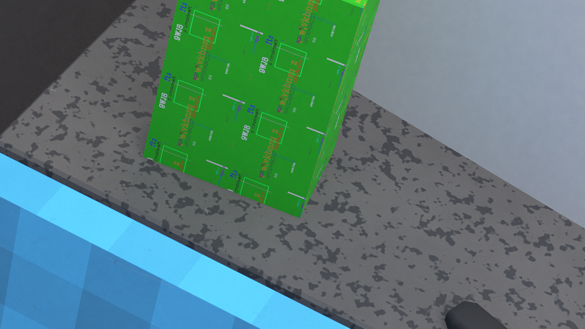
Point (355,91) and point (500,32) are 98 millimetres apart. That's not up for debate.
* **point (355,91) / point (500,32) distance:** 98 millimetres
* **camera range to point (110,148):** 903 millimetres
